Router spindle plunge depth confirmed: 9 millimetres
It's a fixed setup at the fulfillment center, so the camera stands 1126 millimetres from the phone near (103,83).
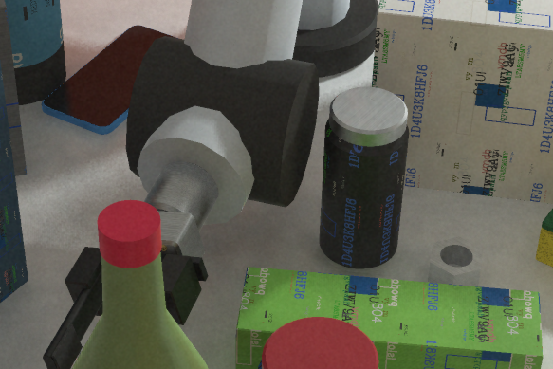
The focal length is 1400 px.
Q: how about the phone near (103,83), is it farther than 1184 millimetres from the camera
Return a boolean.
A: false
